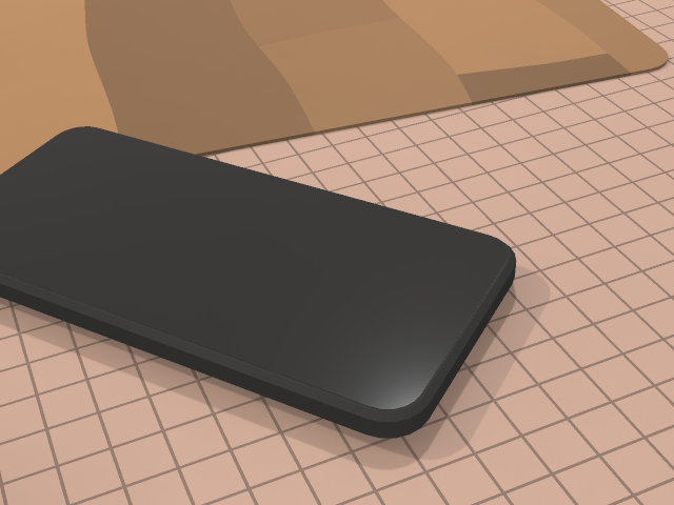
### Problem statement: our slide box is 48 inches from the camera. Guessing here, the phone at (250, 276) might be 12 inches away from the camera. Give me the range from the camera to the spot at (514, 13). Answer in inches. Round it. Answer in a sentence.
It's 15 inches away.

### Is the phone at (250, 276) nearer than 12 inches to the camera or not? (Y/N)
Y.

